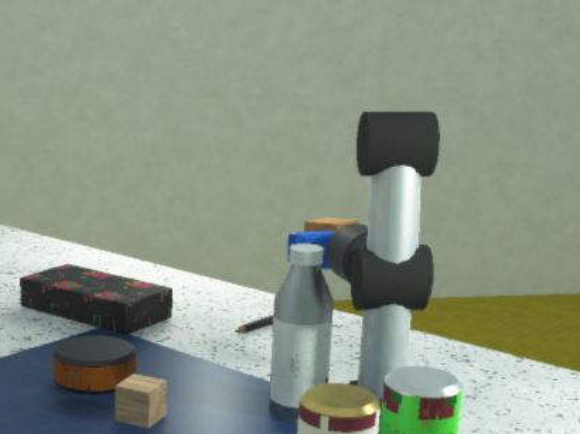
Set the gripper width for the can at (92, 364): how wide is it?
82 mm
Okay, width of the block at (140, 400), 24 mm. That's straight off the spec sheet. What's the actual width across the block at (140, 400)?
24 mm
